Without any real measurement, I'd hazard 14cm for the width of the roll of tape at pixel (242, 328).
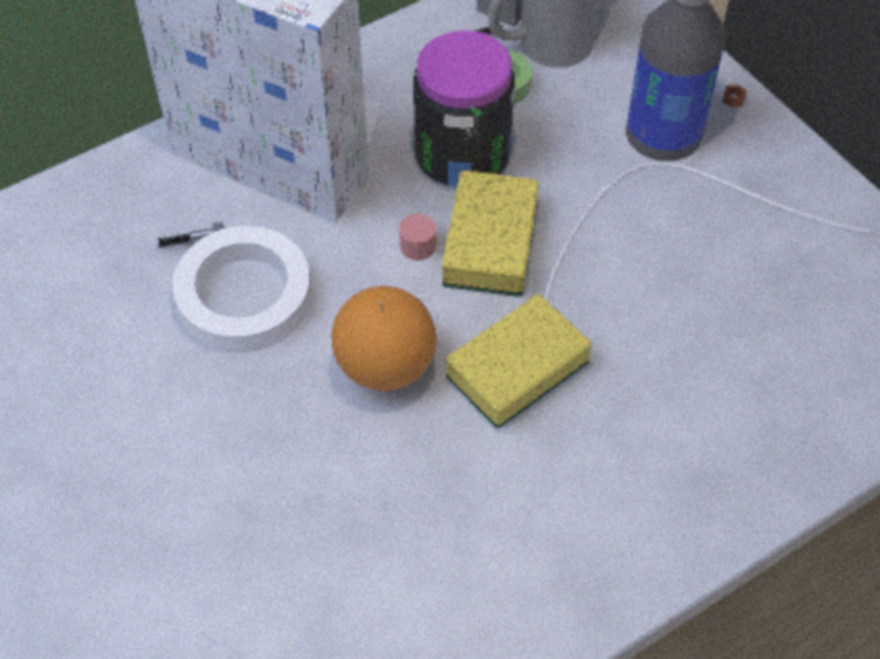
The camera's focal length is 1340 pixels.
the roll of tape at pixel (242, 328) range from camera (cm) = 106.6
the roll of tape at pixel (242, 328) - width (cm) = 11
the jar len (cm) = 11.4
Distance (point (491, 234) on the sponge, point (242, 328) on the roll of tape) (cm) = 21.7
